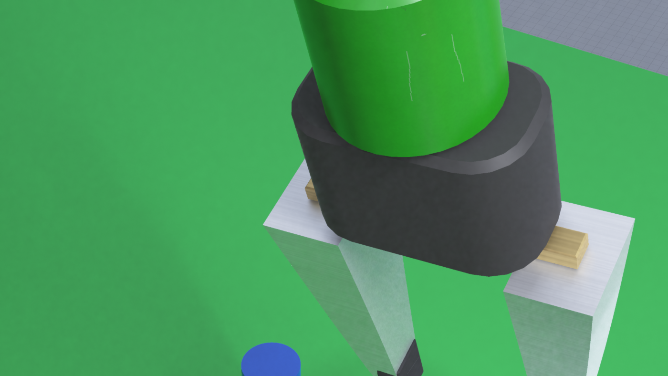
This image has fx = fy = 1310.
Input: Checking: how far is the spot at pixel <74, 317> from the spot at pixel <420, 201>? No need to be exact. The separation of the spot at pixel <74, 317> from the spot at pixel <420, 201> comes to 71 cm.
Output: 71 cm
